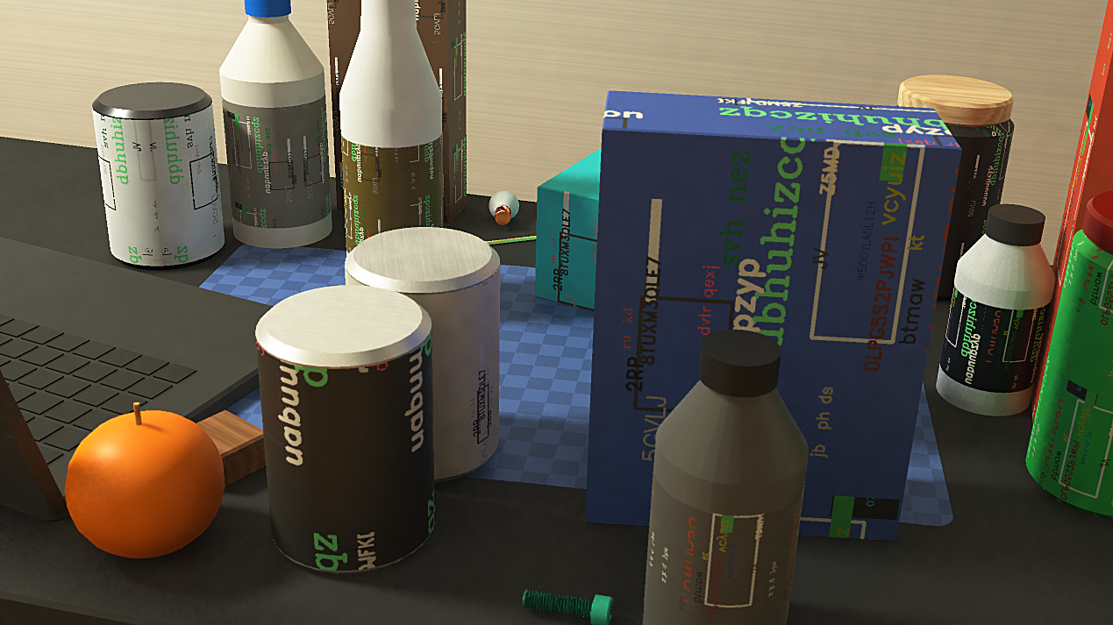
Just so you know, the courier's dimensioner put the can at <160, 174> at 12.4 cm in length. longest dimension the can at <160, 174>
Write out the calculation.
Physical size ≈ 12.4 cm (given)
Answer: 12.4 cm
